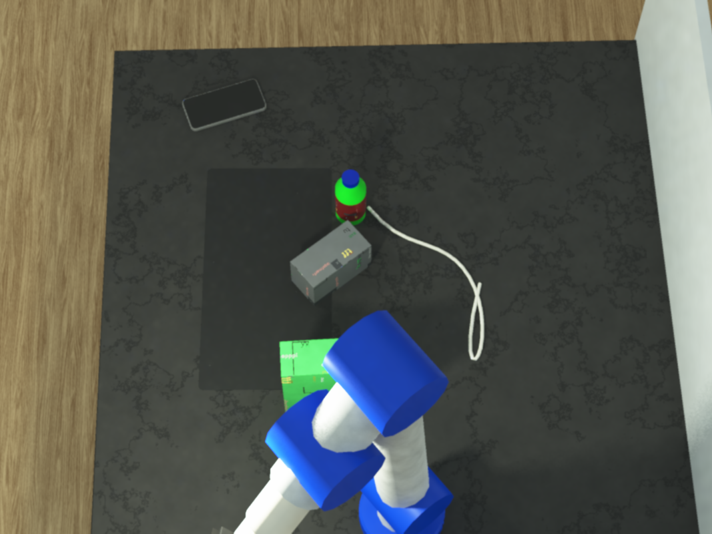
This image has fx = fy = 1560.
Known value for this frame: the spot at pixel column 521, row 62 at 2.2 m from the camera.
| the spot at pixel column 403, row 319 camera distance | 2 m |
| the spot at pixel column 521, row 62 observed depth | 2.2 m |
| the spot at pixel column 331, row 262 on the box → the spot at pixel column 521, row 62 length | 0.4 m |
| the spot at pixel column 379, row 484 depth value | 1.7 m |
